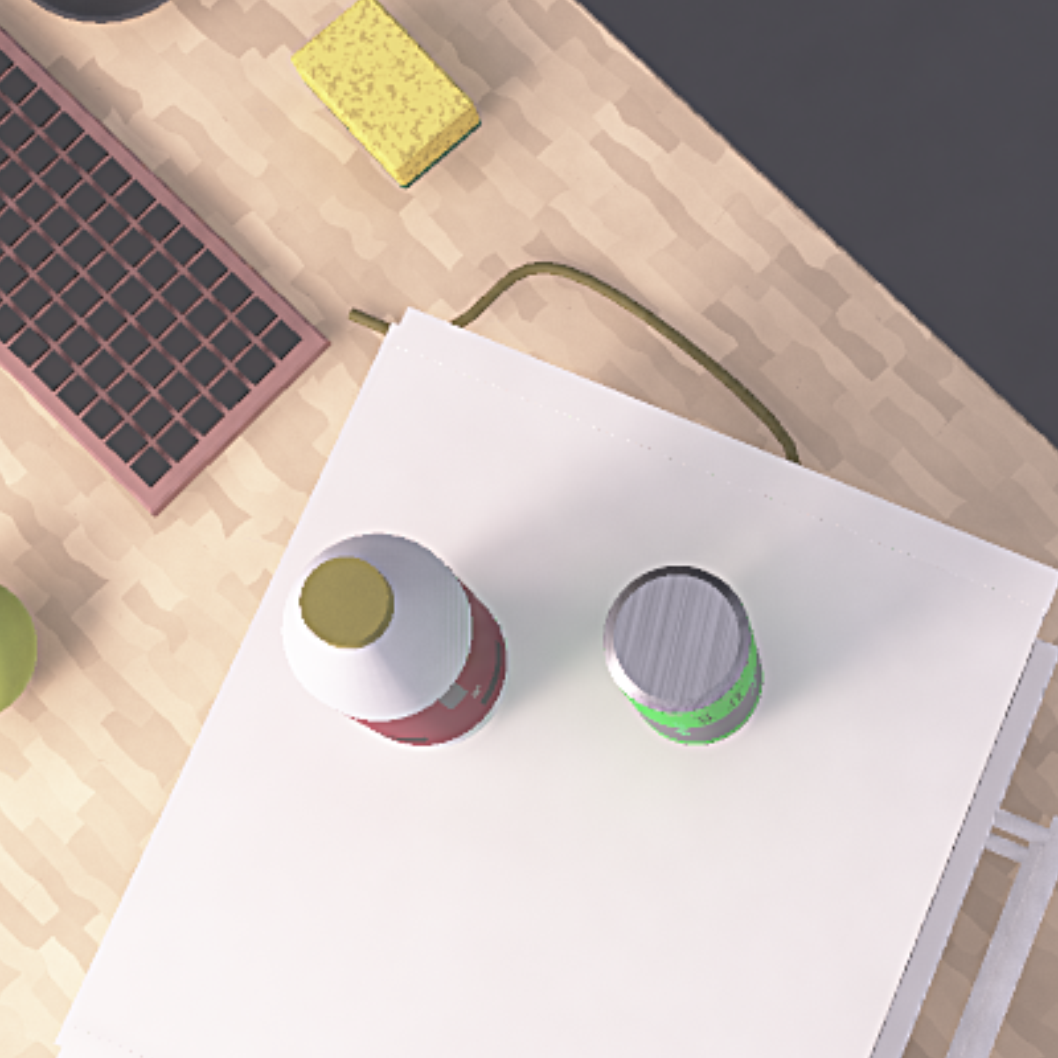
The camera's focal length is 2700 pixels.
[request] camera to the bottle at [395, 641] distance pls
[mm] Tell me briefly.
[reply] 934 millimetres from the camera.
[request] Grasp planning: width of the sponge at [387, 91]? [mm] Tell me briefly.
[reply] Close to 58 millimetres.
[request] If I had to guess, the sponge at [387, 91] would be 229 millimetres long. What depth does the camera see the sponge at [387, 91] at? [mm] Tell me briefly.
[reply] 1454 millimetres or so.
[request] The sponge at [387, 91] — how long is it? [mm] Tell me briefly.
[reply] My estimate is 95 millimetres.
